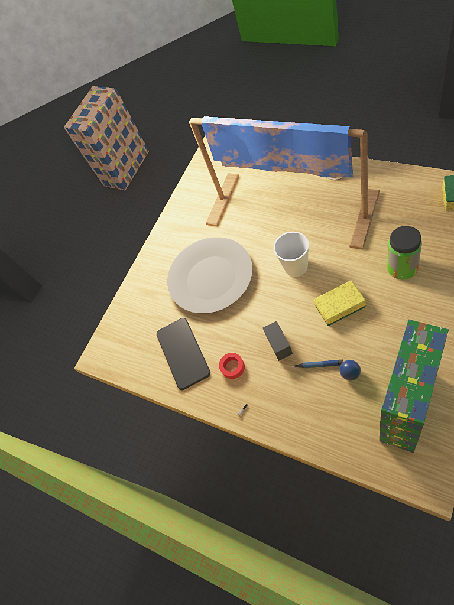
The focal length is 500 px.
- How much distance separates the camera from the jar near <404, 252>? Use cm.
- 95.3 cm
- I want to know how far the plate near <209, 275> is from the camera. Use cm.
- 116.2 cm
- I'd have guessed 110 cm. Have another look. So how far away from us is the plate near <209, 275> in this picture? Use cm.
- 116.2 cm
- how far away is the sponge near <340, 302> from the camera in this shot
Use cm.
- 102 cm
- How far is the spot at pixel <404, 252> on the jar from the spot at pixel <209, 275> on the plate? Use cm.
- 43.2 cm
